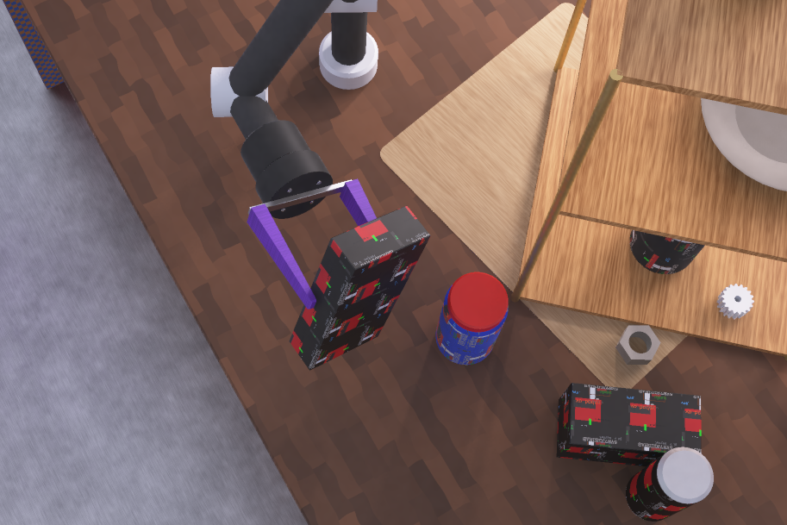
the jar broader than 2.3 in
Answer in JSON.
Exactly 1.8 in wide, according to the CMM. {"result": false}
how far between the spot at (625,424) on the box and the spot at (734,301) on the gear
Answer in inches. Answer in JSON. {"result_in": 6.1}
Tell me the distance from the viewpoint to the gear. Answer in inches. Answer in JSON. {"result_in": 36.1}
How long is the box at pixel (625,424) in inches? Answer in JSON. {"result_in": 4.1}
